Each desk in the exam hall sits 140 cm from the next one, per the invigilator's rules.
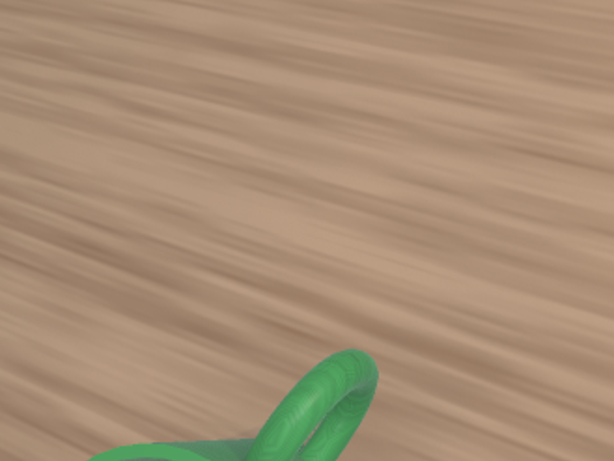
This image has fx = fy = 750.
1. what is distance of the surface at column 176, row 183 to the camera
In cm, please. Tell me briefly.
It's about 28.4 centimeters away.
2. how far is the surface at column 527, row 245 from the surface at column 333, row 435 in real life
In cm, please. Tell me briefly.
roughly 8.7 centimeters
